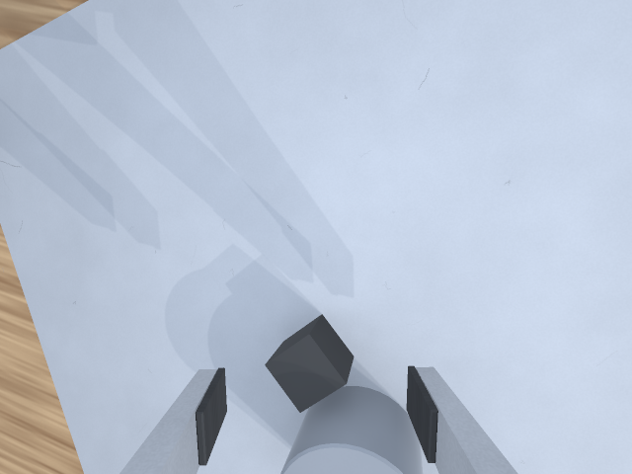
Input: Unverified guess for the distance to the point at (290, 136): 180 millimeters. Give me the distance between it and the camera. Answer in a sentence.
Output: Its depth is about 151 millimeters.
